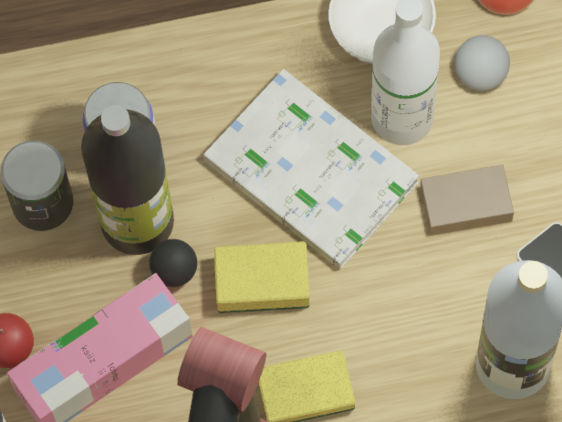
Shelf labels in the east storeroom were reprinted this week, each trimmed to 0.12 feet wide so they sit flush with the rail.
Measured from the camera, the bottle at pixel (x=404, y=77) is 9.2 feet away.
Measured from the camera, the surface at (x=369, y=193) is 9.6 feet away.
